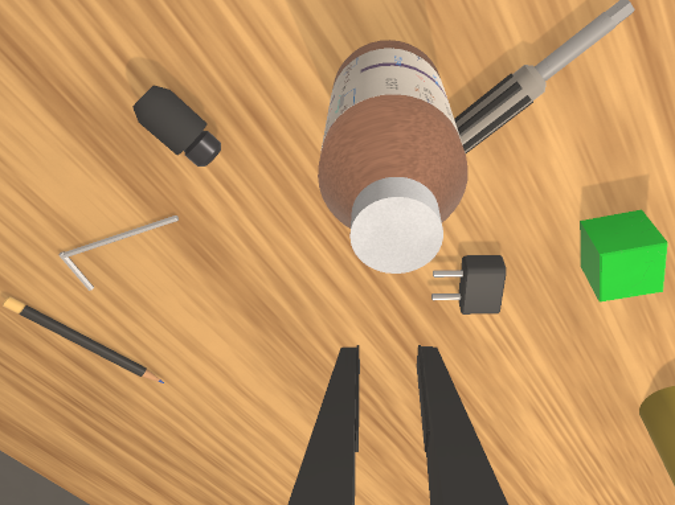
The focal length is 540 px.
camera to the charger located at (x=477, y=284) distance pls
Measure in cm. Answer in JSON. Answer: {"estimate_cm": 32.5}
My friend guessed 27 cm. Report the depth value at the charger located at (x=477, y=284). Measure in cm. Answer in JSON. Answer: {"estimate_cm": 32.5}
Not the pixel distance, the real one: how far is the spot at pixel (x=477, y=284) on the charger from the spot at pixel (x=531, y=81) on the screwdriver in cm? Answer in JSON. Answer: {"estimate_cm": 12.7}
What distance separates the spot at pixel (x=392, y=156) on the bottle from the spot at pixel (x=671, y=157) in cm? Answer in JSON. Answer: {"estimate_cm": 20}
